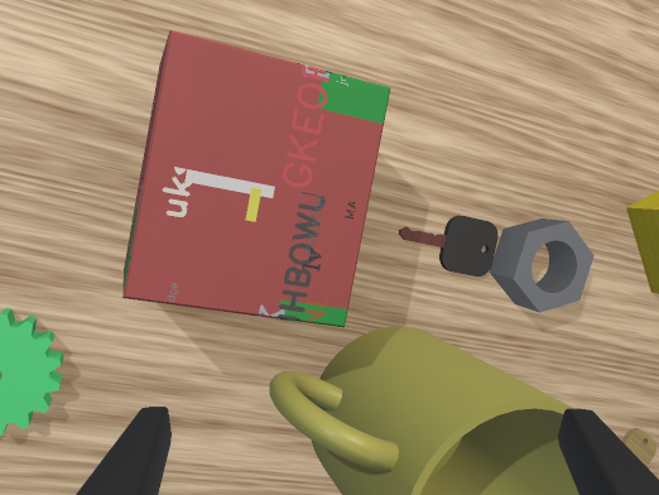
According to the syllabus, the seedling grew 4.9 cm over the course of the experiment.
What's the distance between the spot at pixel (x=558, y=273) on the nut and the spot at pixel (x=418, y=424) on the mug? 13.9 cm.
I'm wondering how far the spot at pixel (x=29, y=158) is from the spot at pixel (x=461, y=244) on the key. 18.9 cm.
